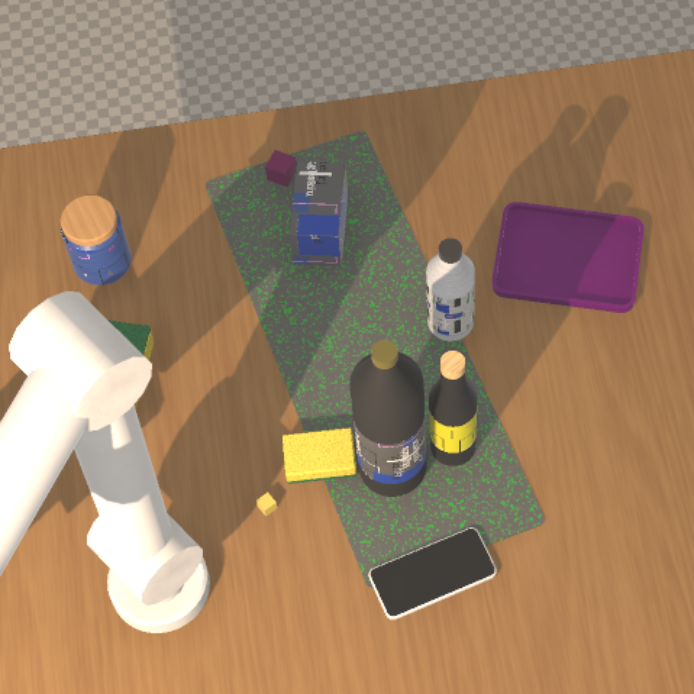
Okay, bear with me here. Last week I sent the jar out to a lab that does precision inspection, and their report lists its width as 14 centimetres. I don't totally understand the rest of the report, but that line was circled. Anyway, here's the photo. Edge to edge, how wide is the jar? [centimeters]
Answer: 14 centimetres
